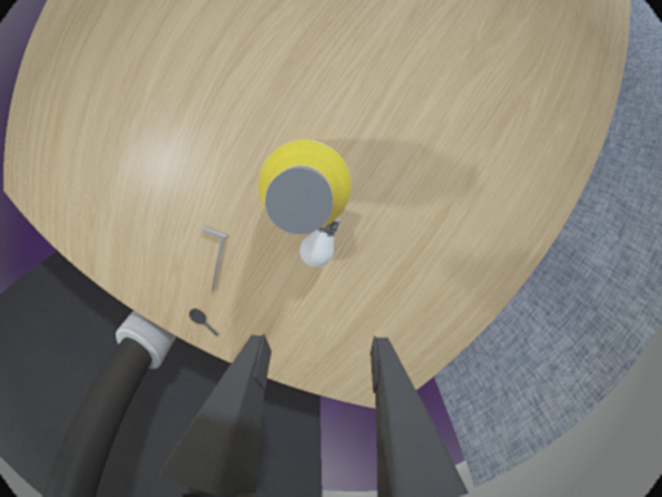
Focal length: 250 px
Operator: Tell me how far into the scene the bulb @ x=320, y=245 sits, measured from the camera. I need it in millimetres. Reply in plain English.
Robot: I'd say 216 millimeters.
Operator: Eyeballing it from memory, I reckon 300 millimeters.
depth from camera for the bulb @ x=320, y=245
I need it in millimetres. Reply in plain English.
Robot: The depth is 216 millimeters.
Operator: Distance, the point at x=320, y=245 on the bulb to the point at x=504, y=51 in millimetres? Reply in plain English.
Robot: Straight line: 290 millimeters.
